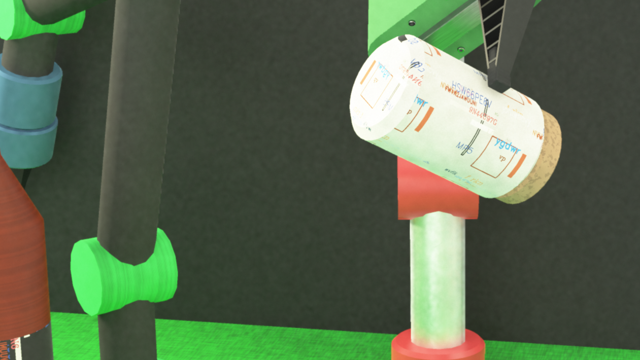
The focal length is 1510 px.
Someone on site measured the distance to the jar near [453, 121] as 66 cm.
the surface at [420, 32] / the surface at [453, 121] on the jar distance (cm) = 8.5
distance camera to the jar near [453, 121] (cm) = 66
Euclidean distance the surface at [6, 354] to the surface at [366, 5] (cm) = 40.2
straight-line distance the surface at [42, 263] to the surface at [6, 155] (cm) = 30.3
